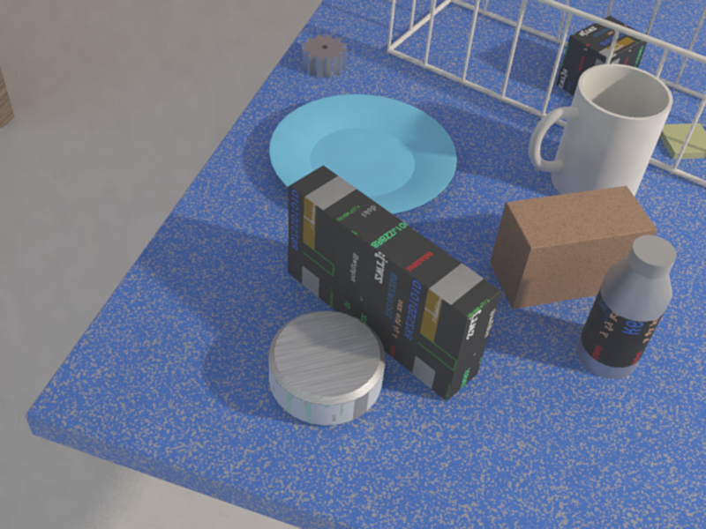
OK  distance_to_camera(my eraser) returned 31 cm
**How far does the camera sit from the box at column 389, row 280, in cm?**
61.2 cm from the camera.

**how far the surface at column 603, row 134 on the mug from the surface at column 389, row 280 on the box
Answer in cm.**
~25.9 cm

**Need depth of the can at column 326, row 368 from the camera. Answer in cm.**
Roughly 61.1 cm from the viewpoint.

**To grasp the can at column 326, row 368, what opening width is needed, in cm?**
It measures about 8.2 cm.

